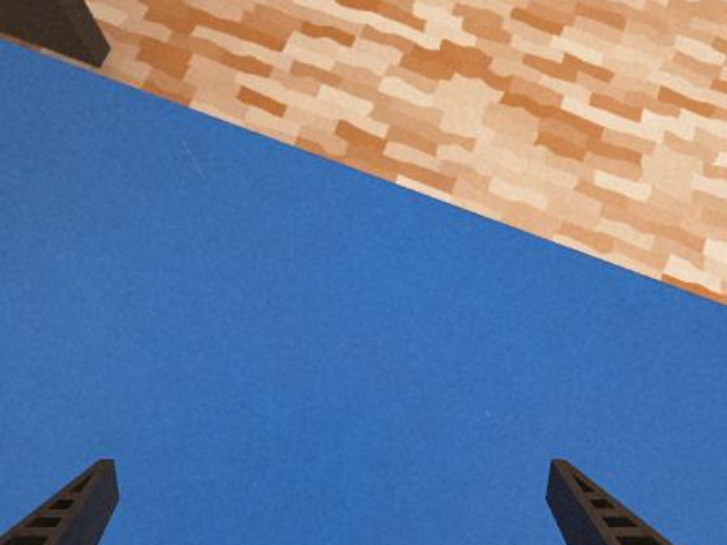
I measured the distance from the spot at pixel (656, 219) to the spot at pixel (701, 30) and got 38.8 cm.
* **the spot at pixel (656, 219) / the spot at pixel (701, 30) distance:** 38.8 cm
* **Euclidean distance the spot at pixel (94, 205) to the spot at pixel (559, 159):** 91.2 cm
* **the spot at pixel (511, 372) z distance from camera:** 18 cm
